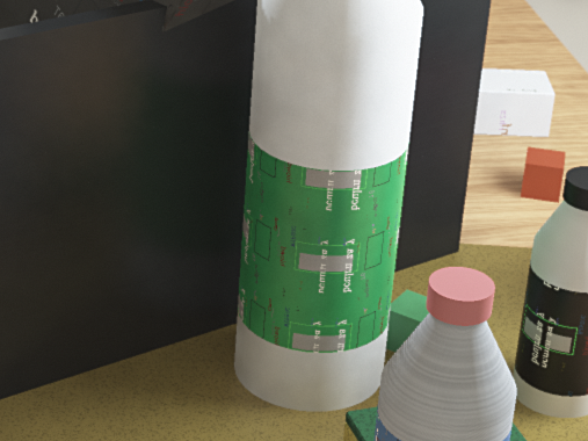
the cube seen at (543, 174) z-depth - 1253 mm
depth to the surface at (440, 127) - 1123 mm
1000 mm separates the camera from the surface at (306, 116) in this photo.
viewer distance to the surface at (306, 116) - 1000 mm
